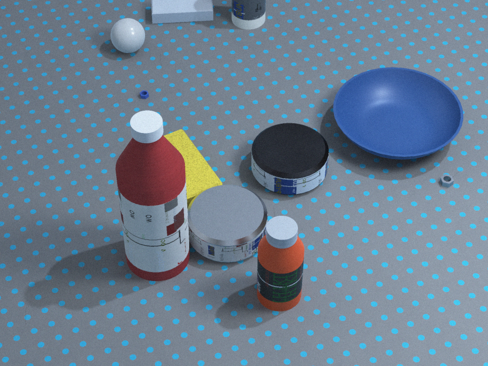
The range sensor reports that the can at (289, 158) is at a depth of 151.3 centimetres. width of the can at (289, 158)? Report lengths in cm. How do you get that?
Depth ≈ 151.3 cm (given)
Opposite edges: (251, 158), (327, 158)
Apparent span = 327 − 251 = 76 px
Focal length ≈ 1100 px
Physical span = depth × apparent span / focal length = 151.3 × 76 / 1100 = 10.5 cm
